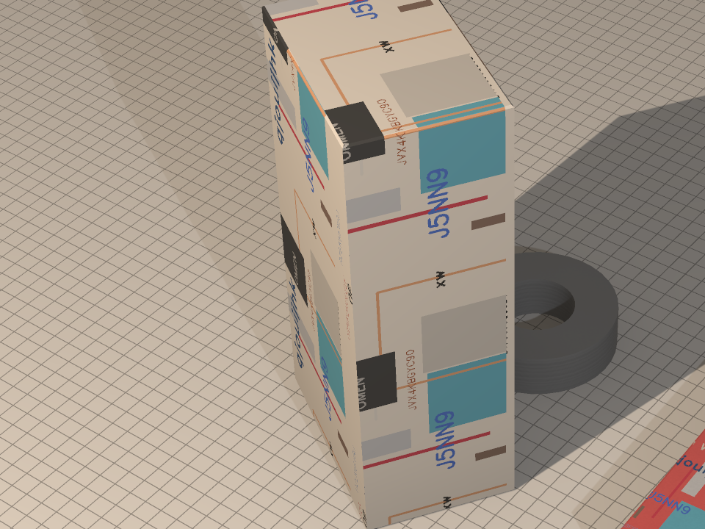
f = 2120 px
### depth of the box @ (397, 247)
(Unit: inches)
28.5

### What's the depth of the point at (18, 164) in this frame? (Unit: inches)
39.2

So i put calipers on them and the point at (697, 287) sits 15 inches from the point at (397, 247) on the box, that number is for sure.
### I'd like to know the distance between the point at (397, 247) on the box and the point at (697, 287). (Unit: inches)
15

